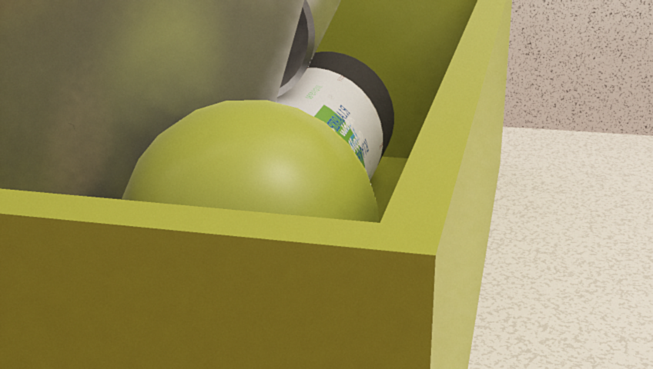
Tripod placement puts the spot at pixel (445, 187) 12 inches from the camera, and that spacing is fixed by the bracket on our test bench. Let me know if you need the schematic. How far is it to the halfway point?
6 inches
